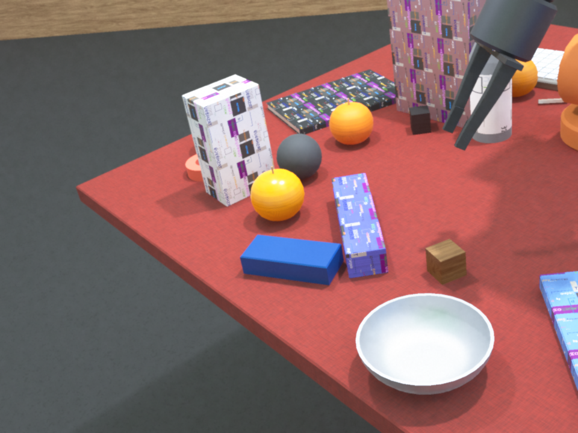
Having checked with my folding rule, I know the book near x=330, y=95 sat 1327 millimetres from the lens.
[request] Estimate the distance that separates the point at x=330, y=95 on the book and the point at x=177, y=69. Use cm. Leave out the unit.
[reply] 252.3
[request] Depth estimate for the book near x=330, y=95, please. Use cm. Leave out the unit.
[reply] 132.7
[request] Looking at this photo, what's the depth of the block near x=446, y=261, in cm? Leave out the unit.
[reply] 82.7
